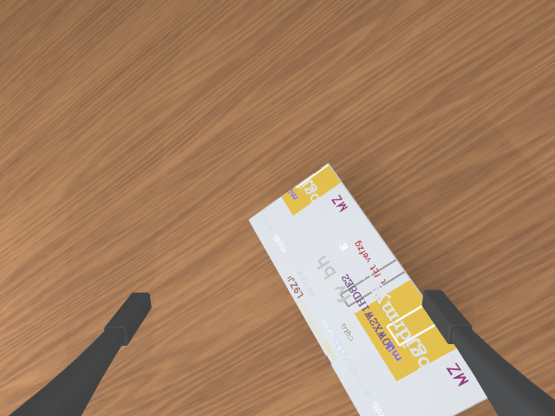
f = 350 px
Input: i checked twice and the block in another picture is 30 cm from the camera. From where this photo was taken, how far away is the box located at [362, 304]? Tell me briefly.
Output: The depth of the box located at [362, 304] is 22.4 cm.
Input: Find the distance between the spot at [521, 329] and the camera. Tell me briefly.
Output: The depth of the spot at [521, 329] is 23.8 cm.
